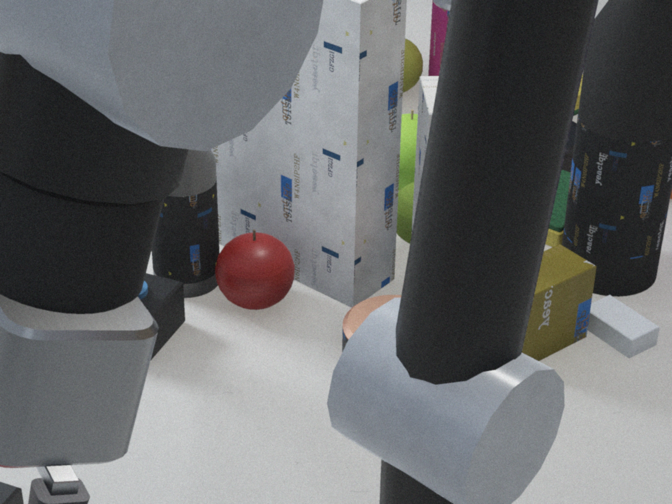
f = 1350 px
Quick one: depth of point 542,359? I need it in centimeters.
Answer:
It's roughly 112.2 cm from the lens.
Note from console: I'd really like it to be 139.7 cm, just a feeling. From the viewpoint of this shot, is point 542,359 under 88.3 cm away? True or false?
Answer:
false
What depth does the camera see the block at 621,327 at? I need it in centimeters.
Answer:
That's 112.9 cm.
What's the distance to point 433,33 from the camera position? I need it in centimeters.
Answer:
Approximately 150.6 cm.
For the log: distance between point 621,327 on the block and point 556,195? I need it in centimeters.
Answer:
The distance is about 20.9 cm.
